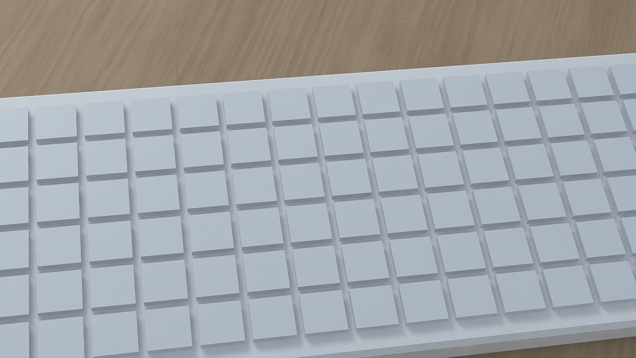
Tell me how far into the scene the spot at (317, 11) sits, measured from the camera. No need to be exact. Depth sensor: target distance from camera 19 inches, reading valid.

19 inches

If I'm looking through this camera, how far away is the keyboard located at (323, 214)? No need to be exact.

About 16 inches

